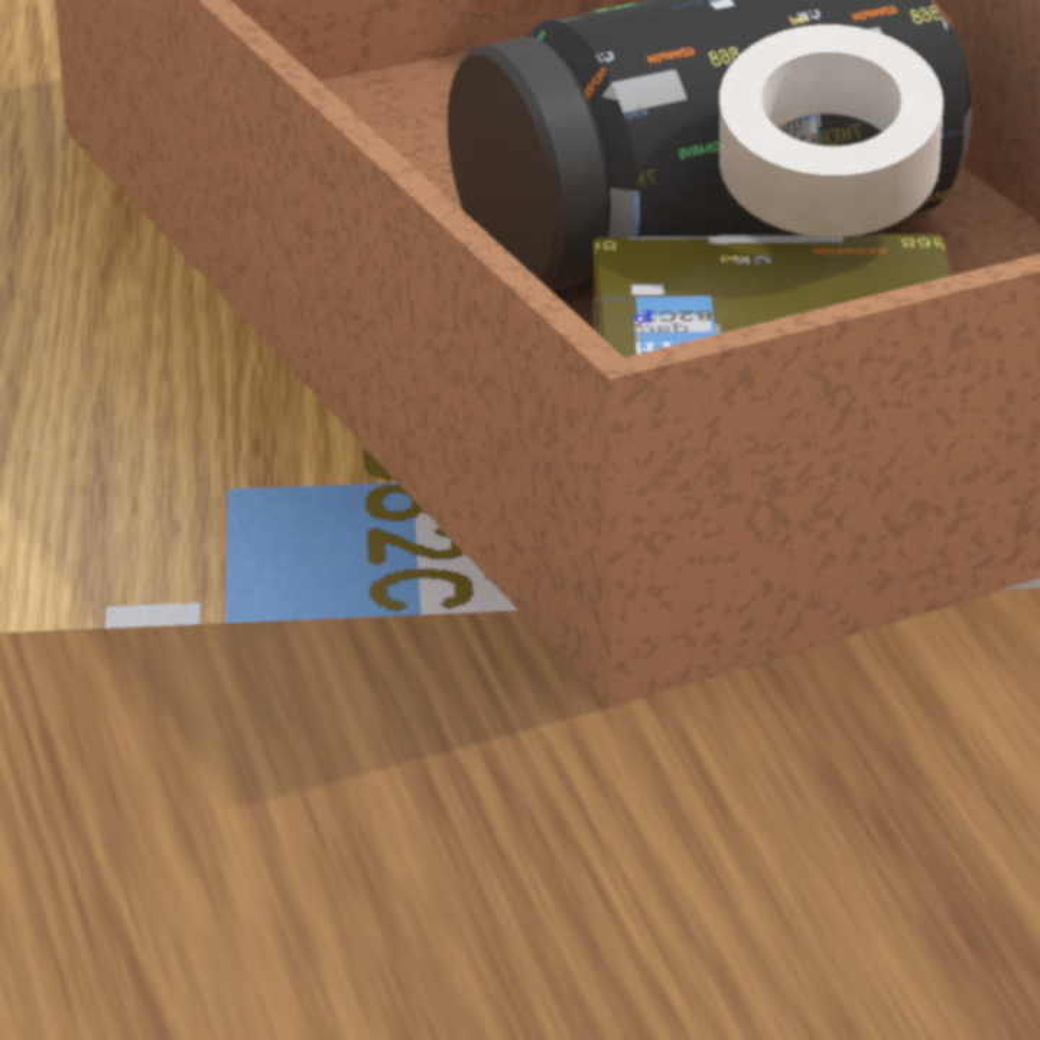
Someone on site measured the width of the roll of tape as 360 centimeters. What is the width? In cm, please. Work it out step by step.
360 centimeters can't be right, so I'll go by the picture.
Distance from the camera ≈ 82.1 cm
Edges: (720, 130), (941, 130)
Apparent size = 941 - 720 = 221 px
Focal length ≈ 3660 px
True size = distance from the camera * apparent size / focal length = 82.1 * 221 / 3660 = 5.0 cm
